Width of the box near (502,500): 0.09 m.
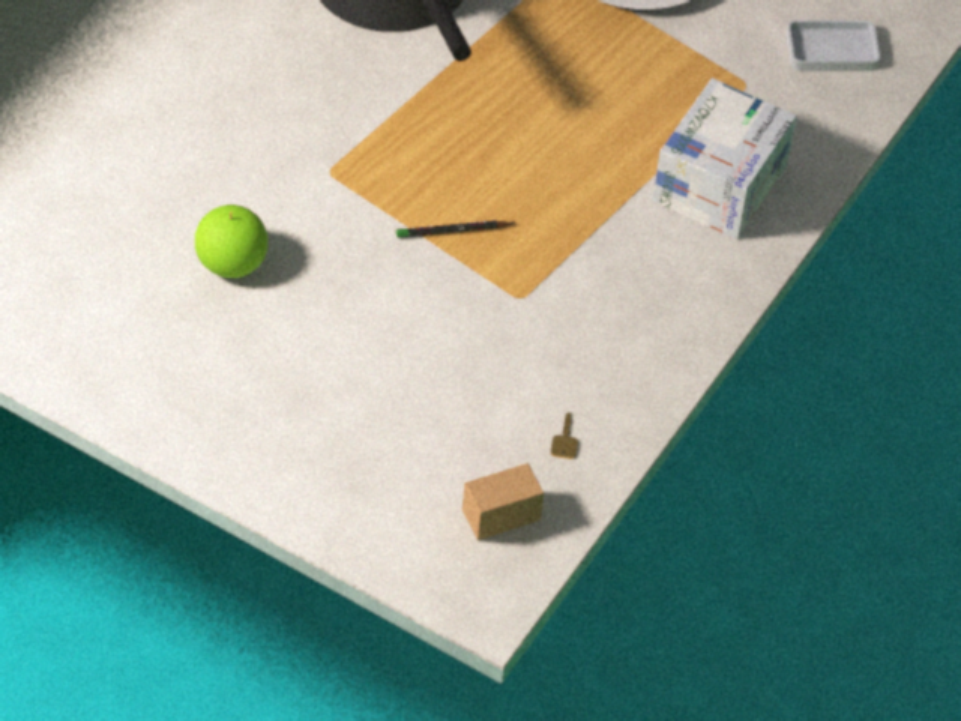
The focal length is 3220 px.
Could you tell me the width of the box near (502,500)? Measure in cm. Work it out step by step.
Real size = 9.0 cm (given)
So the width is 9.0 cm.
